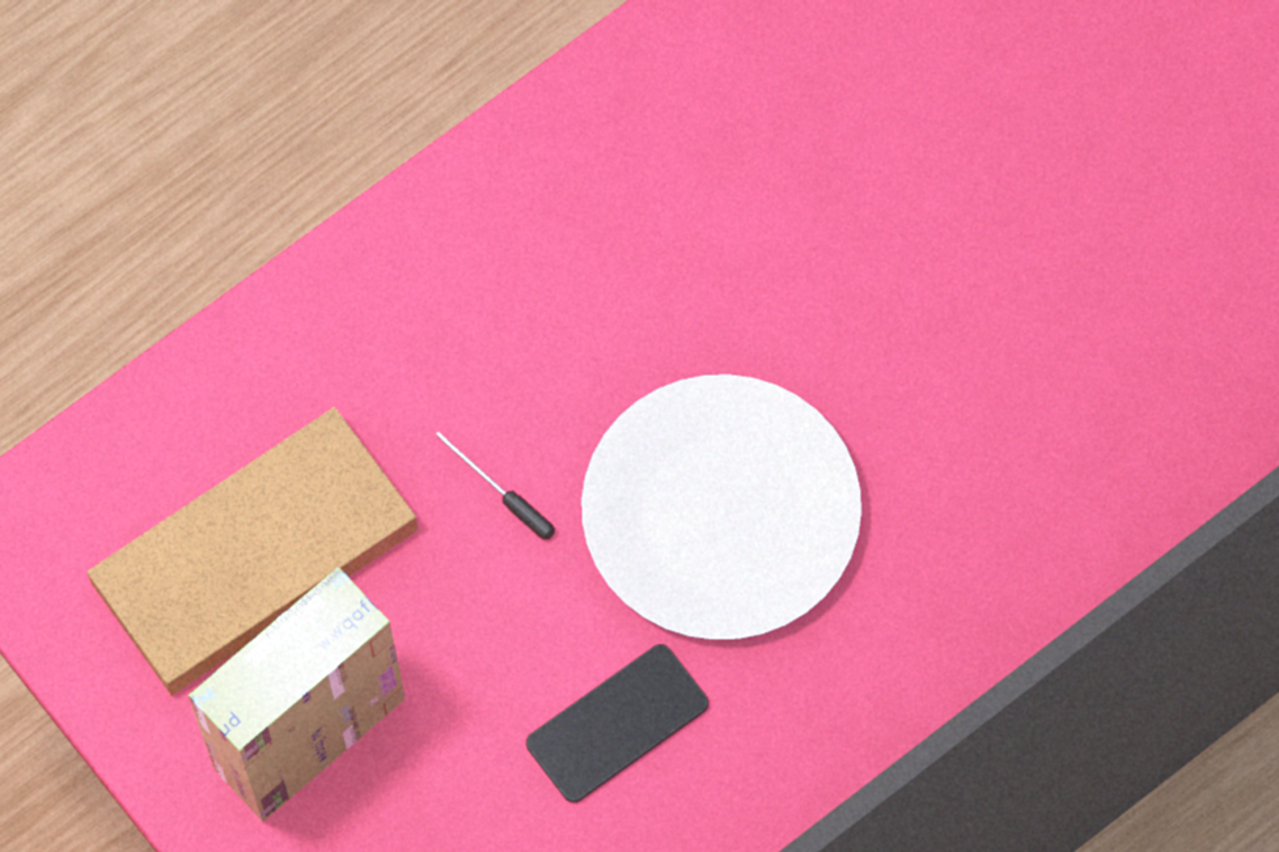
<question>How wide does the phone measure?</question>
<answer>It's about 0.07 m across.</answer>
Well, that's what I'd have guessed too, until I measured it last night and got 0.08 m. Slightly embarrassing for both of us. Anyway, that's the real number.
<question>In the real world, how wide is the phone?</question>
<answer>0.08 m, going by the figure you gave.</answer>
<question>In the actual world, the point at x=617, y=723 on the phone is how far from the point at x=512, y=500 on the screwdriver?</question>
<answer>I get 0.24 m.</answer>
